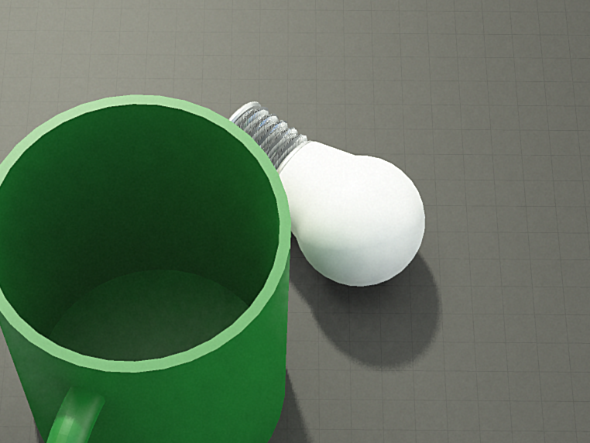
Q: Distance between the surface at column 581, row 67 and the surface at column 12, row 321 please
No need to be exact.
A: ~26 centimeters
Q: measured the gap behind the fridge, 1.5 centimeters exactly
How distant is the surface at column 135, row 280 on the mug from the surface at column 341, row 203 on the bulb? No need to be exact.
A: ~8 centimeters
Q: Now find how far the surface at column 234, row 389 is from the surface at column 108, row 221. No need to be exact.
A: ~8 centimeters
